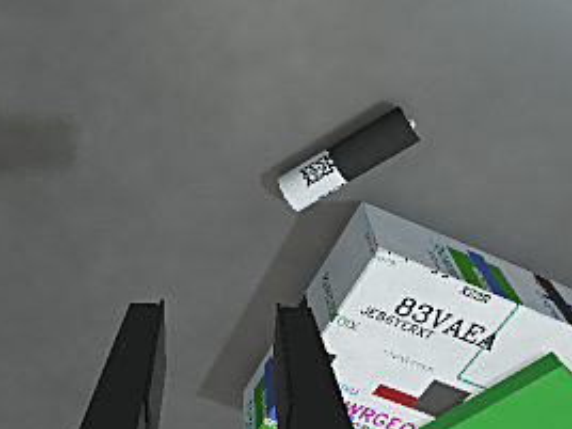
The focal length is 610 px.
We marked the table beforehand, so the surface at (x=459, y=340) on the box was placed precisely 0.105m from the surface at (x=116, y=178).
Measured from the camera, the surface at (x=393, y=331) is 0.168m away.
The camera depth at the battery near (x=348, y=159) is 0.16m.
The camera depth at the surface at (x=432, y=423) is 0.185m.
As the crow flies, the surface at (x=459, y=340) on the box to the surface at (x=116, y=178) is 0.105m.
